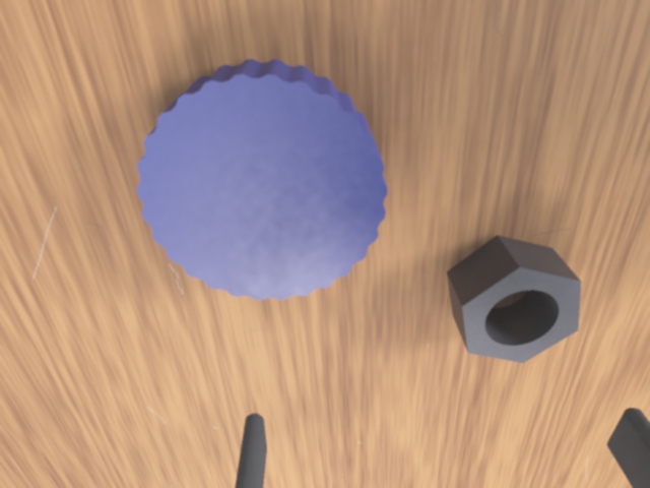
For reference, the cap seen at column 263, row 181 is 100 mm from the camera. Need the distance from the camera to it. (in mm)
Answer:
100 mm.
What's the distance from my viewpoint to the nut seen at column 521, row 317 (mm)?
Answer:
138 mm.
